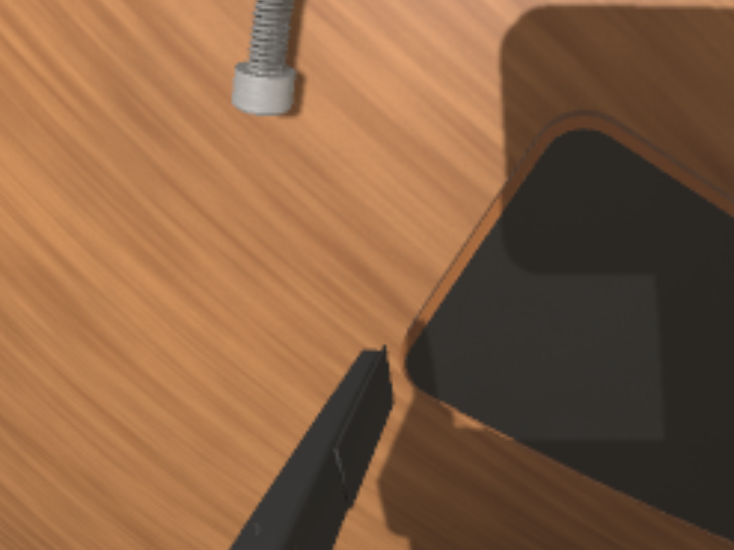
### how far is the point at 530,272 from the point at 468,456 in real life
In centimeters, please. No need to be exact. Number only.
6

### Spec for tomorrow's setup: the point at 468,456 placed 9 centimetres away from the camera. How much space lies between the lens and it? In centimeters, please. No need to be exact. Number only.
18

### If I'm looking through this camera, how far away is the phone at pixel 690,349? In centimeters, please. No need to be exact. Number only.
14

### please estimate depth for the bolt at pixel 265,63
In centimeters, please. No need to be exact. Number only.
14

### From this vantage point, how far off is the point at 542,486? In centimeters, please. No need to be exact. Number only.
18

